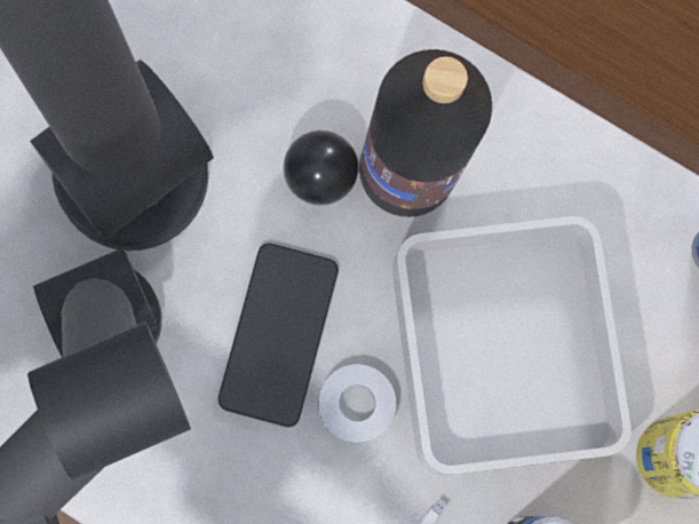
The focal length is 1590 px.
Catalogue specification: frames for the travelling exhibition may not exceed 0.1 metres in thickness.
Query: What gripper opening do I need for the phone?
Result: About 0.07 metres.
